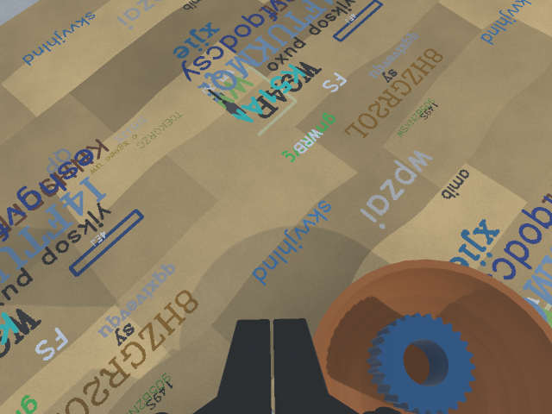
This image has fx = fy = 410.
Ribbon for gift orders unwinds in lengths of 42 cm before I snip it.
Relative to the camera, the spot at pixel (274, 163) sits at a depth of 19 cm.
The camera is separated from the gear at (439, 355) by 14 cm.
